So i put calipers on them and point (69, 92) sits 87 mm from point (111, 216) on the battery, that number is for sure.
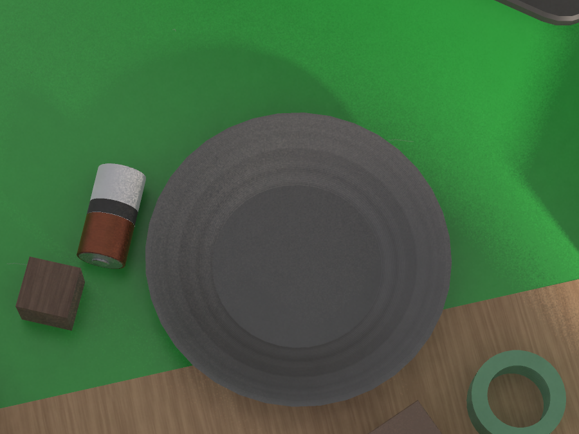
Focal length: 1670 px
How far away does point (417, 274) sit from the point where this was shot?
865 mm

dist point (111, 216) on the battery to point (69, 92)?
87 mm

